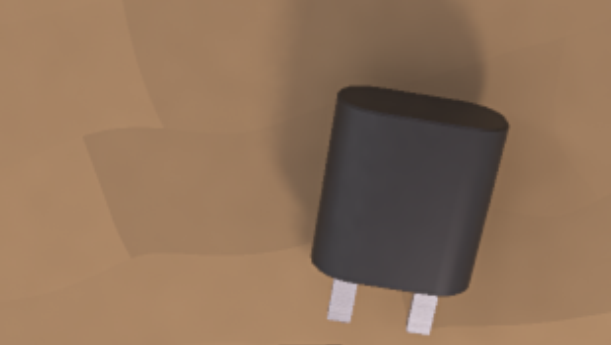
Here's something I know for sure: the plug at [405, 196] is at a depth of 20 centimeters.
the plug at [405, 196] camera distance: 20 centimeters
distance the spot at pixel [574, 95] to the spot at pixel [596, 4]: 2 centimeters
